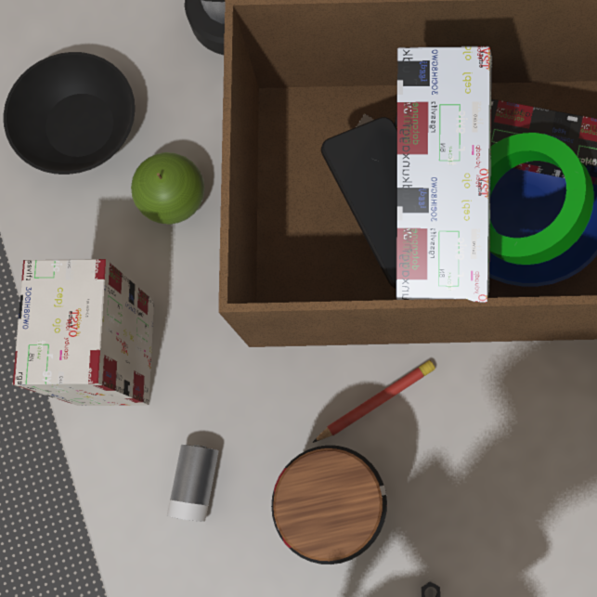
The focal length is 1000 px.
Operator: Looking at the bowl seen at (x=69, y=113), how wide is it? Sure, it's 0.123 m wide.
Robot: 0.123 m.
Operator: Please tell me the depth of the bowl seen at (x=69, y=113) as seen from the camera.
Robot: 0.976 m.
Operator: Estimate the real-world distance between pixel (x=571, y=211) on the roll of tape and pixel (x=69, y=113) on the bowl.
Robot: 0.499 m.
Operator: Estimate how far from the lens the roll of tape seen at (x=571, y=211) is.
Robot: 0.805 m.
